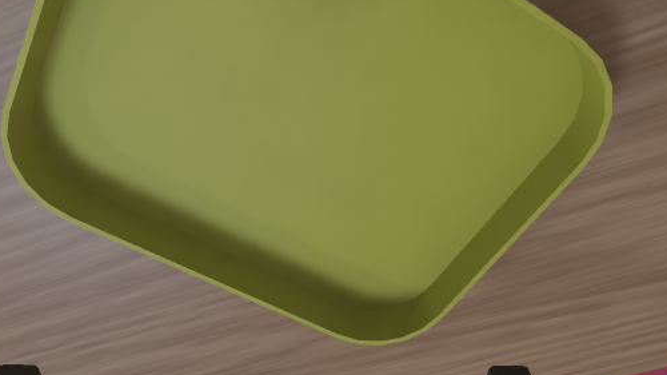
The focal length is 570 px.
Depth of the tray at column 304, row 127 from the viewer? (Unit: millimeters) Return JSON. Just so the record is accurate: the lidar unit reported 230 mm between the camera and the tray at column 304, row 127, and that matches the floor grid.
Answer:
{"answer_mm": 230}
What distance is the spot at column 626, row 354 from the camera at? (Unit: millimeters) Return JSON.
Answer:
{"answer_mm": 299}
